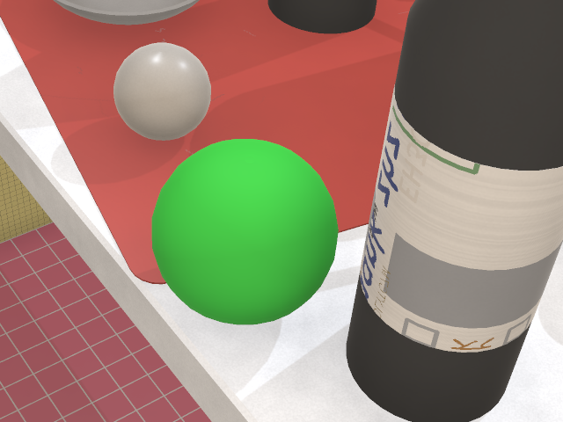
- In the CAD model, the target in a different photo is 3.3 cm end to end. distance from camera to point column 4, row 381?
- 115.5 cm
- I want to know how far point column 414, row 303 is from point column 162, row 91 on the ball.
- 16.1 cm
